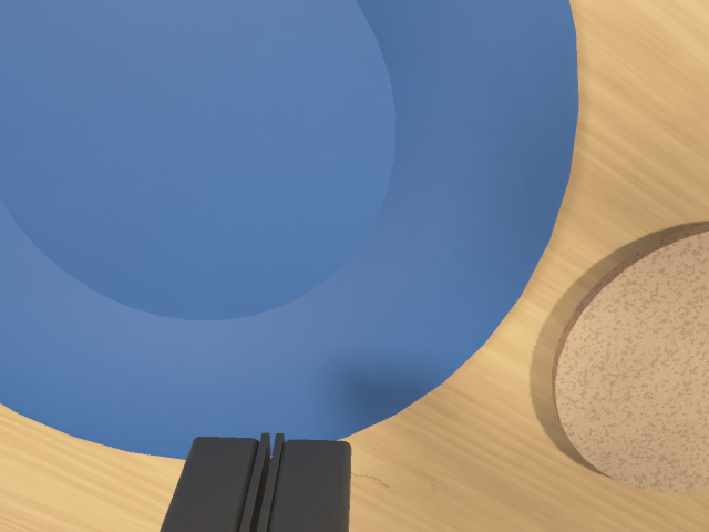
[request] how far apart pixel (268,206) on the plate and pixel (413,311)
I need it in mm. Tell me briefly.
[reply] It's about 45 mm.
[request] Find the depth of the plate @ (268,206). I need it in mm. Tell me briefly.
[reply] 155 mm, roughly.
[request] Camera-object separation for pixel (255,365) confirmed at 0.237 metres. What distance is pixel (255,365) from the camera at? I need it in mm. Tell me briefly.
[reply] The camera is 237 mm from pixel (255,365).
